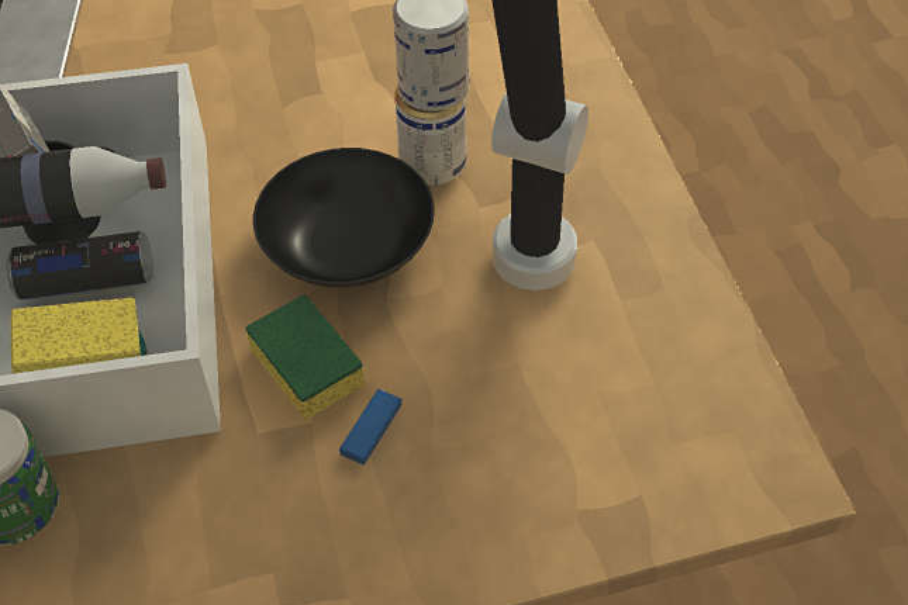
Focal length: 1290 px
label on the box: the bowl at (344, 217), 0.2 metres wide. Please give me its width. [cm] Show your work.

True size = 20.0 cm (as stated)
There's nothing to calculate: the width is 20.0 cm.
